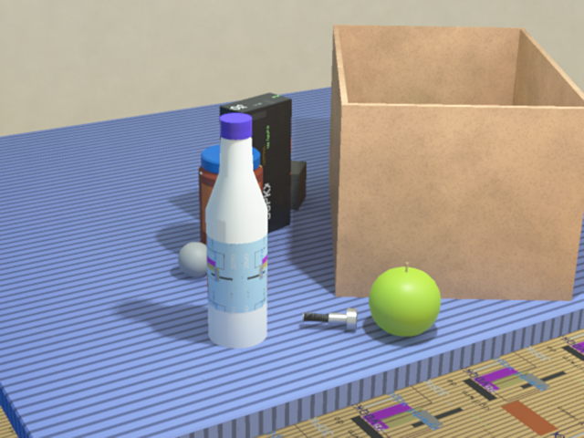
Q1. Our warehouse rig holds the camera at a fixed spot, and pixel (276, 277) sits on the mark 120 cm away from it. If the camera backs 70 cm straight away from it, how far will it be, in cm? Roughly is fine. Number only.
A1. 190

